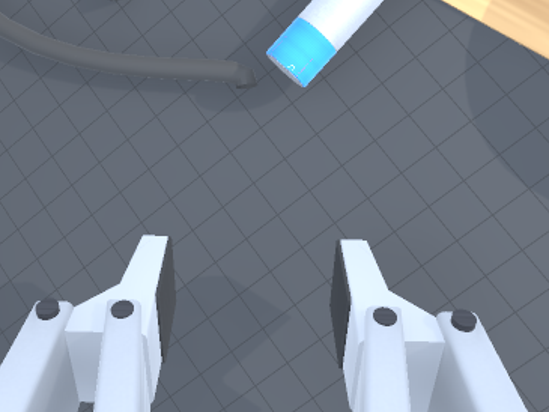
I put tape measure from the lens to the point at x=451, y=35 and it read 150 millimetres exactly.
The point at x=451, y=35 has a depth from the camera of 150 millimetres.
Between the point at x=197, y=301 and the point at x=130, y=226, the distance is 29 millimetres.
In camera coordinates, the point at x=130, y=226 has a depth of 163 millimetres.
